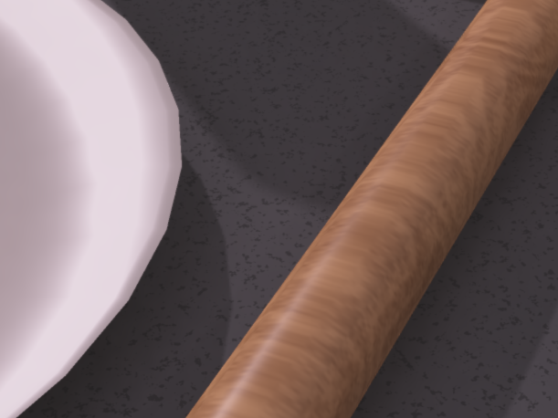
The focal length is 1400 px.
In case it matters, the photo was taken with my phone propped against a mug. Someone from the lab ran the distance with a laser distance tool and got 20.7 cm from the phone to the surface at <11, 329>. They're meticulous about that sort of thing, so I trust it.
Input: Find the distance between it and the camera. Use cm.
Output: 20.7 cm.
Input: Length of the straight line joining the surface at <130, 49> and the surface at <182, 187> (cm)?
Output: 3.1 cm.
